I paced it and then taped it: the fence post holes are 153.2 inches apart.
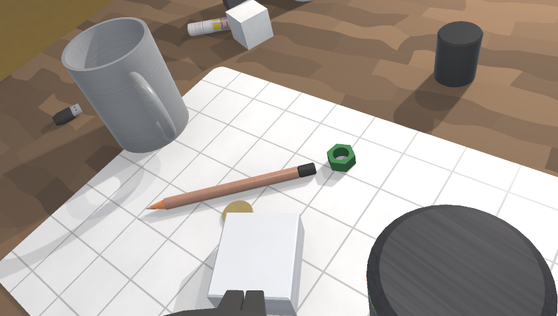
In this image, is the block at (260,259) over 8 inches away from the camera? yep
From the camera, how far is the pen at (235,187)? about 12.9 inches
